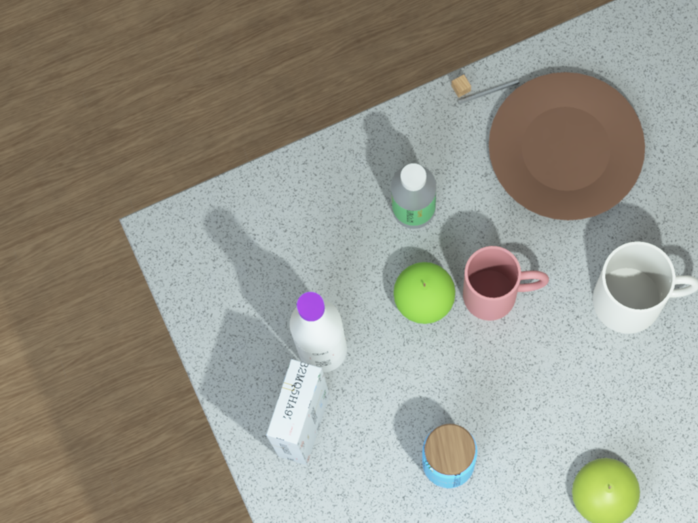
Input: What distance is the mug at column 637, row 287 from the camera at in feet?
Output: 6.8 feet.
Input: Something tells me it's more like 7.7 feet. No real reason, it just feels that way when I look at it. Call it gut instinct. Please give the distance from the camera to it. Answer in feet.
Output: 6.8 feet.
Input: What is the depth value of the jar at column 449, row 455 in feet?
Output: 6.2 feet.
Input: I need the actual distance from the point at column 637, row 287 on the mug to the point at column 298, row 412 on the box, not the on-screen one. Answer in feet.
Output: 1.6 feet.
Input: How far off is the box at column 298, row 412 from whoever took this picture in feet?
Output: 6.1 feet.
